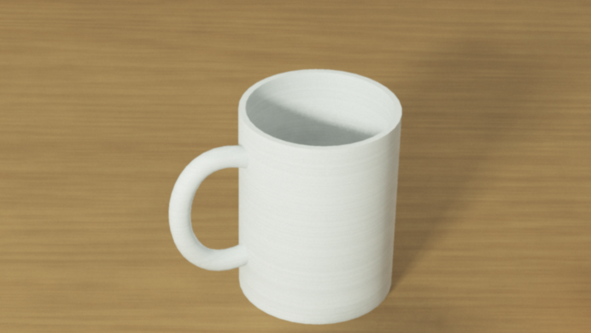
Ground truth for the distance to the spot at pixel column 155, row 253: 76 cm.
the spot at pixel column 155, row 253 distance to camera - 76 cm
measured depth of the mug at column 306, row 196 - 68 cm
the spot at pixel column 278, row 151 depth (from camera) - 67 cm
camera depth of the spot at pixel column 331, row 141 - 74 cm
